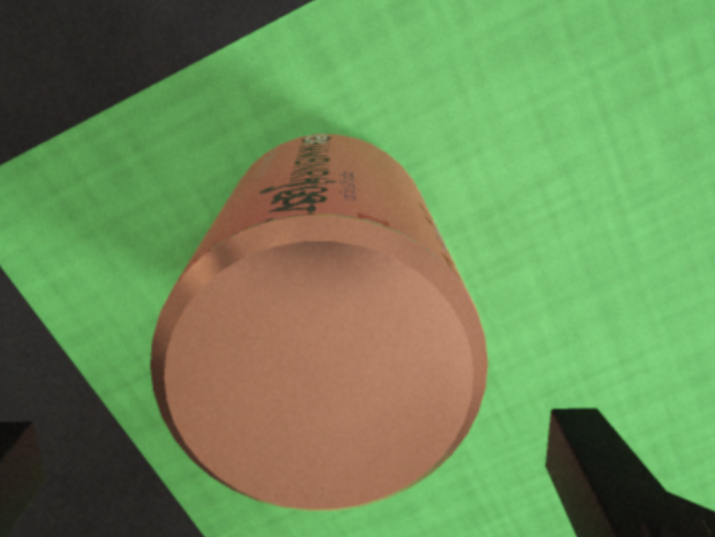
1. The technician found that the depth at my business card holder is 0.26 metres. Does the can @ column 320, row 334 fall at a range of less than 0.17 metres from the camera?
yes
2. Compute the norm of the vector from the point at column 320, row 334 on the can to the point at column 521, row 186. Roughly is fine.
0.13 metres
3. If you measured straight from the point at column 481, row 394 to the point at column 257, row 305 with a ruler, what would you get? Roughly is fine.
0.05 metres
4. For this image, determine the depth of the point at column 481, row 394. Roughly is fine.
0.14 metres
